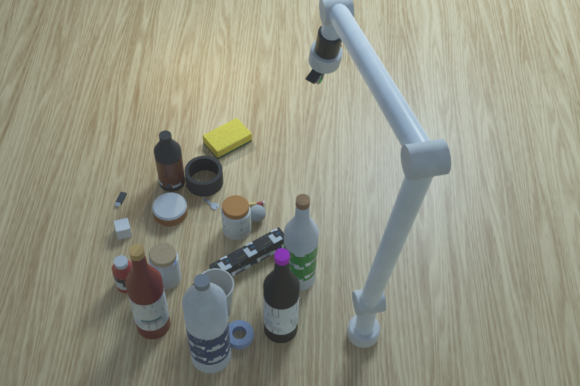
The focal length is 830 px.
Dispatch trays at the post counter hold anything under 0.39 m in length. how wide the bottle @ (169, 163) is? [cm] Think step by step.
Depth ~ 202.9 cm
Edges: (156, 163), (181, 158)
Apparent span = sqrt((181 - 156)**2 + (163 - 158)**2) = 25 px
Physical span = depth * apparent span / focal length = 202.9 * 25 / 830 = 6.1 cm
